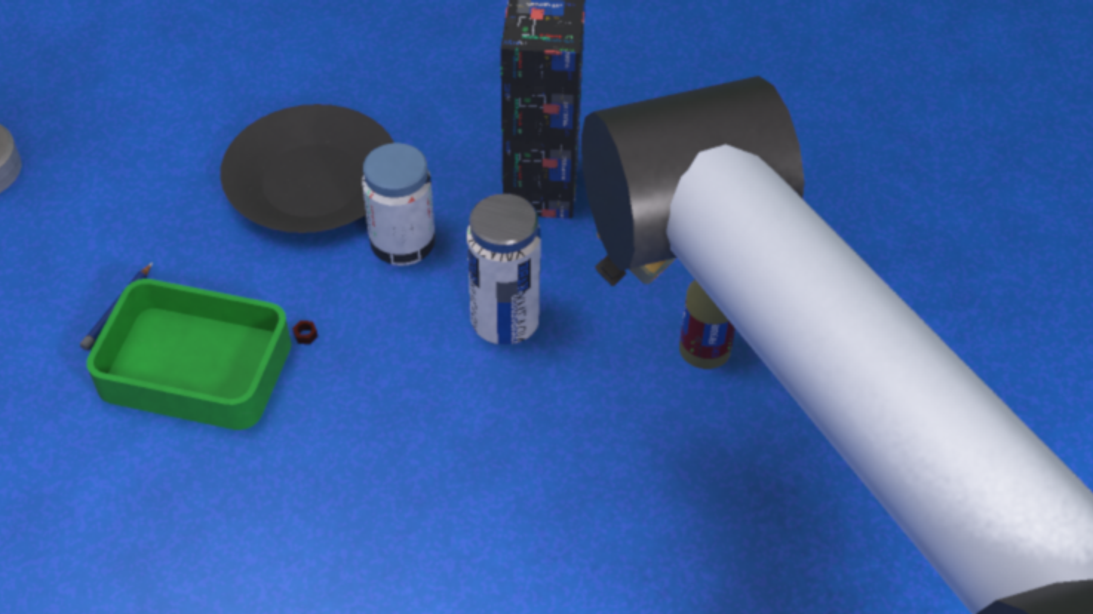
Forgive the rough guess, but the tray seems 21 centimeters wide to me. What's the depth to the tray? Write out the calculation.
Real span ≈ 15.9 cm
Opposite edges: (100, 334), (280, 372)
Span in the image = √((280 − 100)² + (372 − 334)²) = 184 px
Focal length ≈ 1430 px
Depth = focal length × real span / span in the image = 1430 × 15.9 / 184 = 123.6 cm
